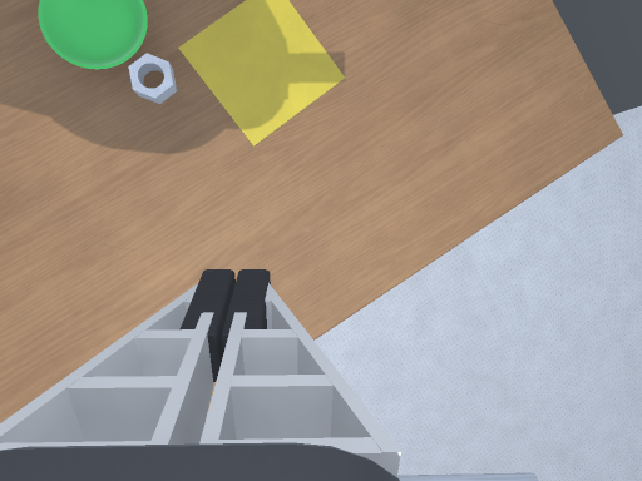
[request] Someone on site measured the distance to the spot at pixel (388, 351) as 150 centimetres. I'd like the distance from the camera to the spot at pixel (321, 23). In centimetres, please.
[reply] 45.4 centimetres
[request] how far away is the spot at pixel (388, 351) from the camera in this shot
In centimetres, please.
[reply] 150 centimetres
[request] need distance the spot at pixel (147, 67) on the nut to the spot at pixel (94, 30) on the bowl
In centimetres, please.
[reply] 6.2 centimetres
